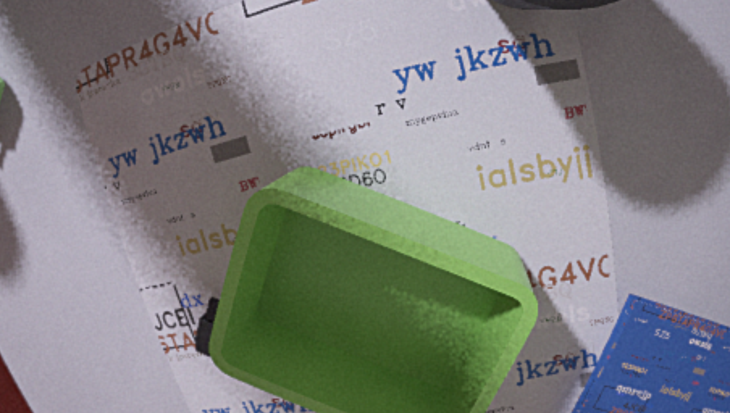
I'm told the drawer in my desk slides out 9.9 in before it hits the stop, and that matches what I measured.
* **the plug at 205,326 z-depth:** 10.8 in
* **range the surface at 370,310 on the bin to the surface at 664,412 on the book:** 6.8 in
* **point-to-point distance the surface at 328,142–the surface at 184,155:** 3 in
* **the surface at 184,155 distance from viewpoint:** 10.4 in
